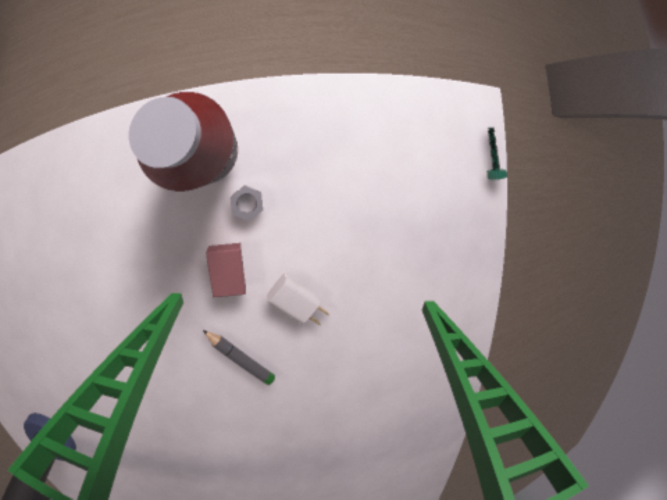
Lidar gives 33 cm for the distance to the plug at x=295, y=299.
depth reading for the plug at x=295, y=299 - 33 cm
